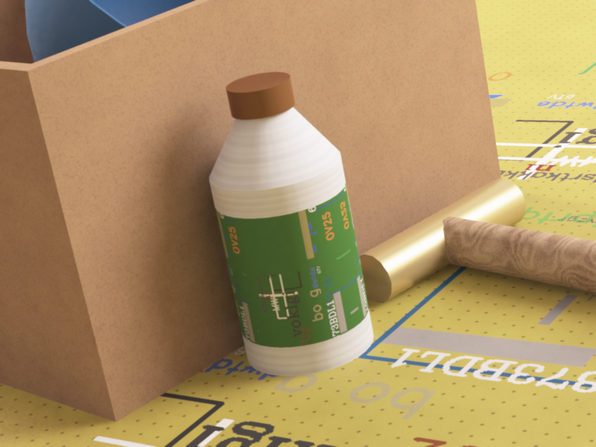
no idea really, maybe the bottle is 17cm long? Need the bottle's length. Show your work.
Distance from the camera ~ 71.6 cm
Endpoints: (256, 74), (315, 372)
Apparent size = sqrt((315 - 256)**2 + (372 - 74)**2) = 304 px
Focal length ~ 1540 px
Actual size = distance from the camera * apparent size / focal length = 71.6 * 304 / 1540 = 14.1 cm
